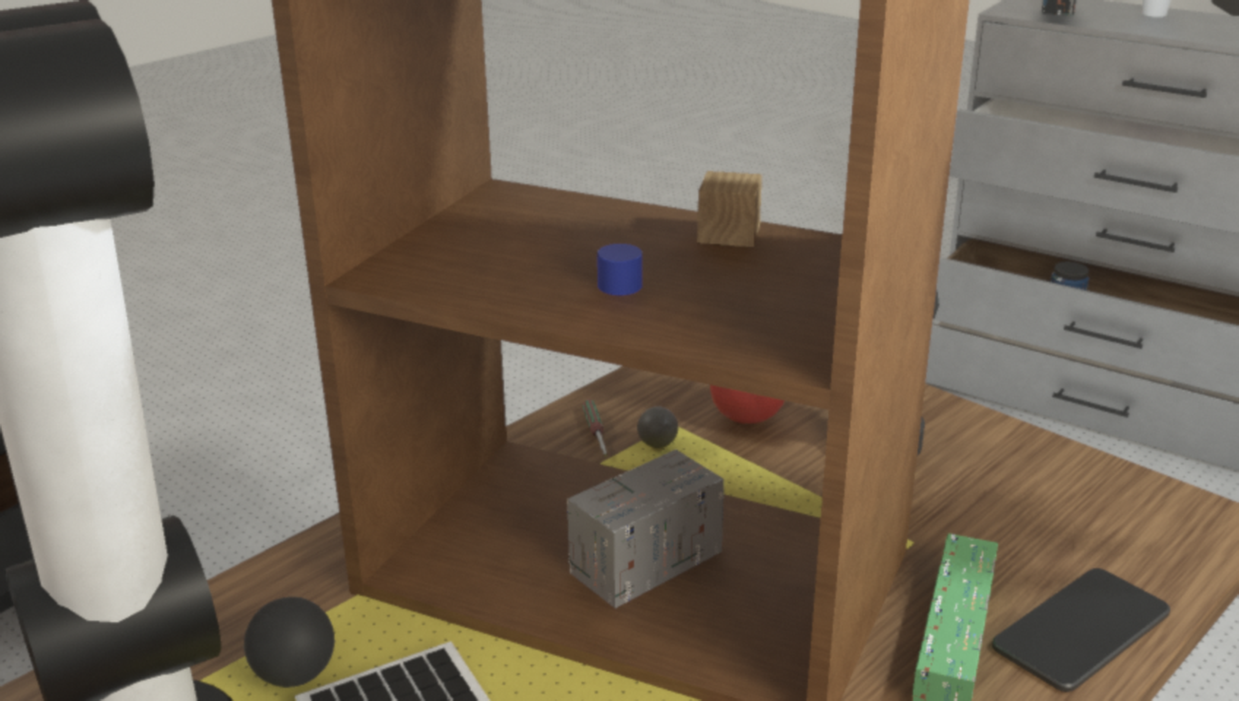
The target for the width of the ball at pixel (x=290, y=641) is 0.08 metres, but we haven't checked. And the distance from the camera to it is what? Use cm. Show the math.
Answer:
Actual span ≈ 6.7 cm
Edges: (244, 642), (333, 642)
Apparent span = 333 - 244 = 89 px
Focal length ≈ 1300 px
Depth = focal length * actual span / apparent span = 1300 * 6.7 / 89 = 97.9 cm
